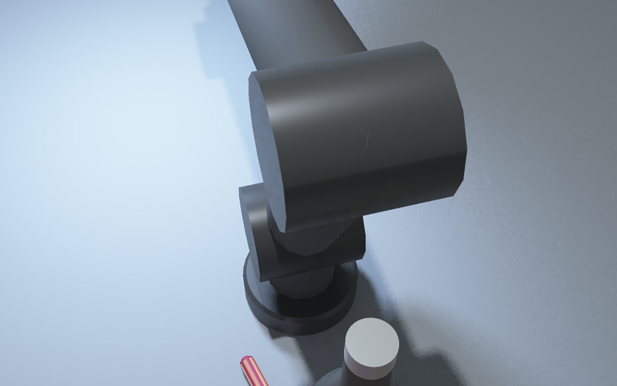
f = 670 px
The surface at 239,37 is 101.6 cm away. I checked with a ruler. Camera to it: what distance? 101.6 cm
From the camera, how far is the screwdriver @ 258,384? 65.9 cm
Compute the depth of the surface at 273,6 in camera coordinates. 45.5 cm
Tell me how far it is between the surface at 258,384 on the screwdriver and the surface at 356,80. 39.7 cm
